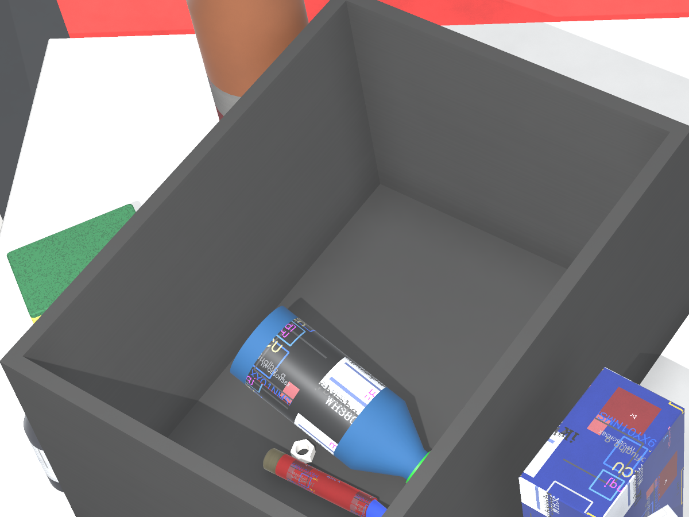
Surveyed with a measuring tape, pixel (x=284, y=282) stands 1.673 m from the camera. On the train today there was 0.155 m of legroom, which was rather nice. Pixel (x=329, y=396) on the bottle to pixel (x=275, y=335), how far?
0.068 m
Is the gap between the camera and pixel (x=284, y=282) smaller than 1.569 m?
no
